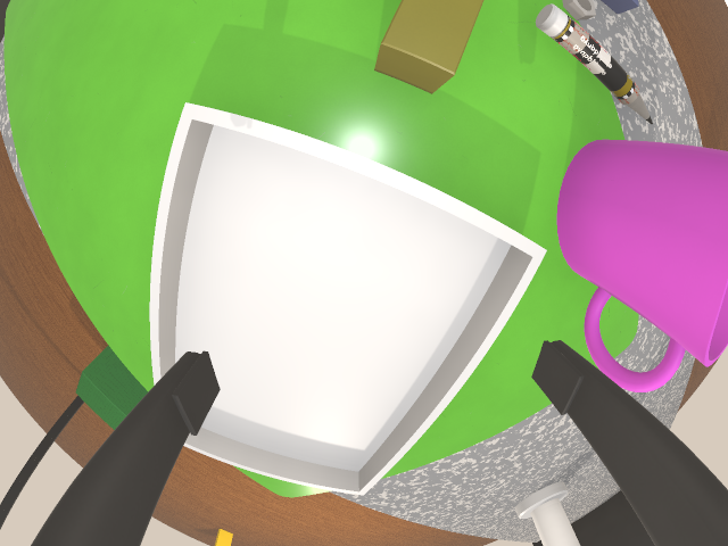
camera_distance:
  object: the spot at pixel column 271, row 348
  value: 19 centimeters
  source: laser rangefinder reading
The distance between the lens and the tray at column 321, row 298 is 17.7 centimeters.
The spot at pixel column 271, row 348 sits 19 centimeters from the camera.
